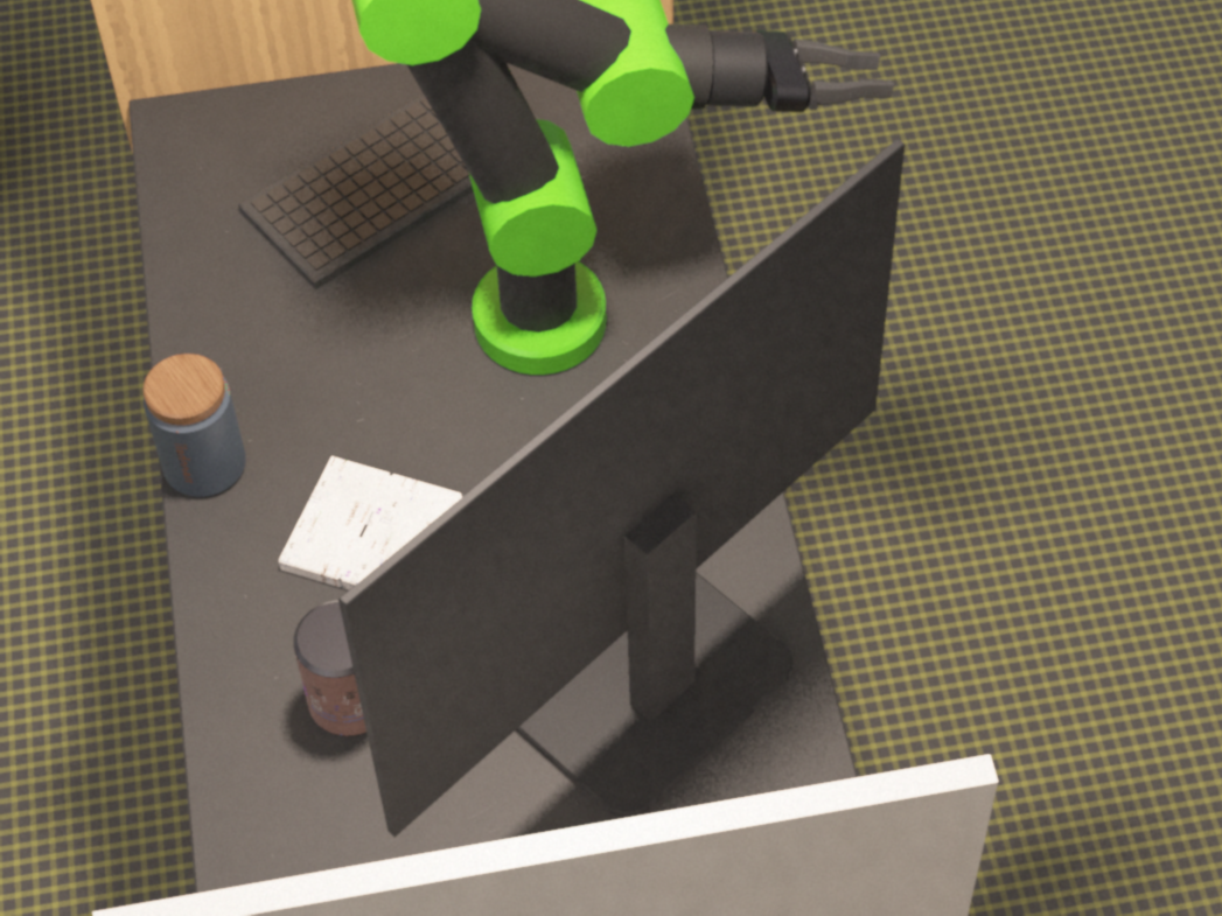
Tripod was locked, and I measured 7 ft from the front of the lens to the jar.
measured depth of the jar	7 ft
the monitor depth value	6 ft
